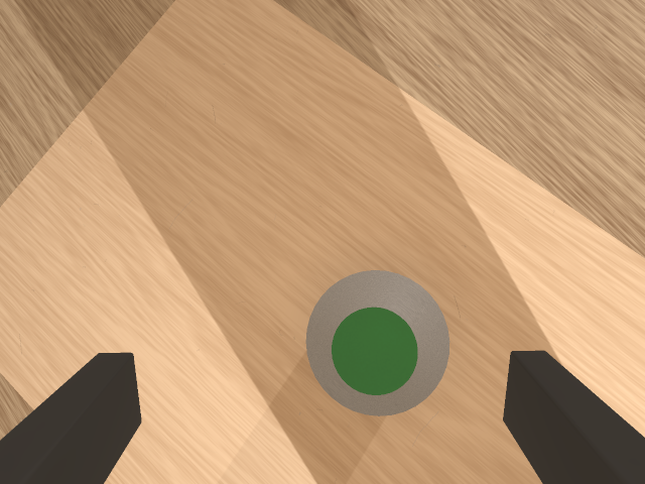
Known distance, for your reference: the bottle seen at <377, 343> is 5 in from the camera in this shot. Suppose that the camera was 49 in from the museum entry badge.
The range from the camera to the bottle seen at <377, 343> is 5 in.
